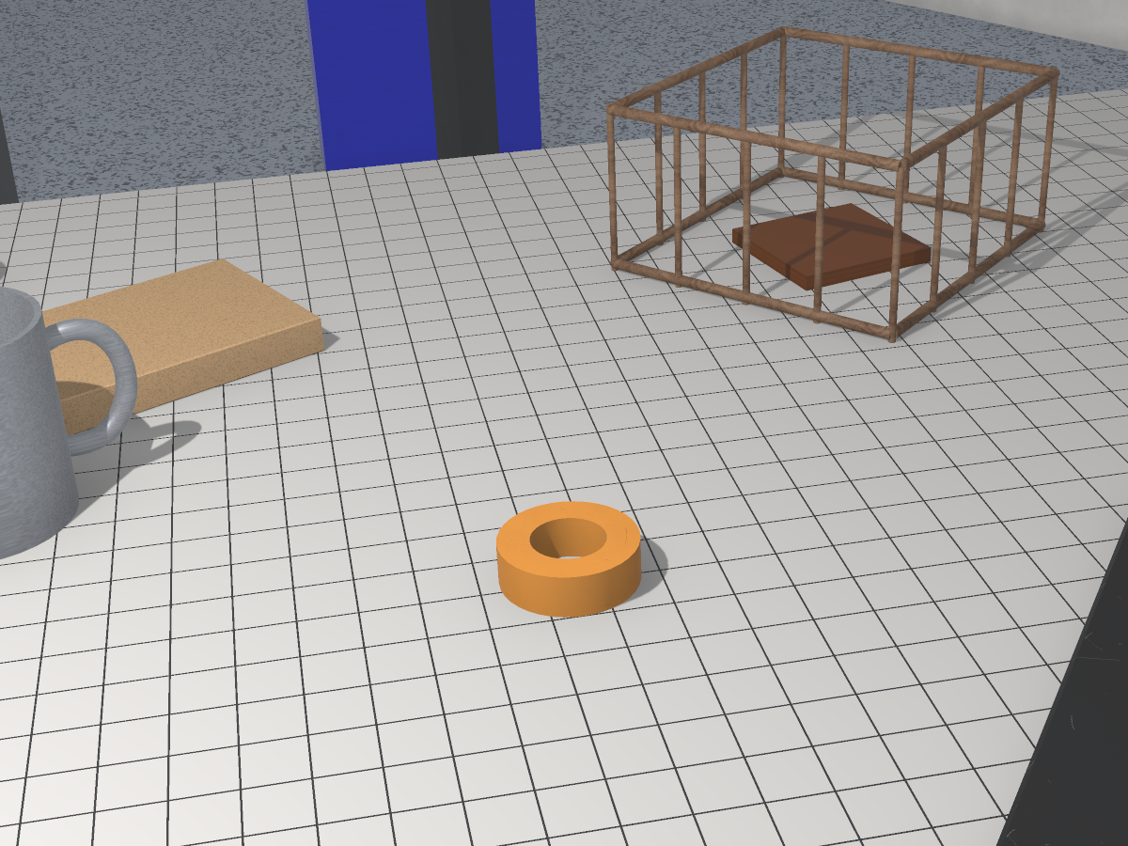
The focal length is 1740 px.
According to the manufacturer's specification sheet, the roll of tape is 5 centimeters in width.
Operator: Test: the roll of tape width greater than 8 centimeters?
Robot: No.
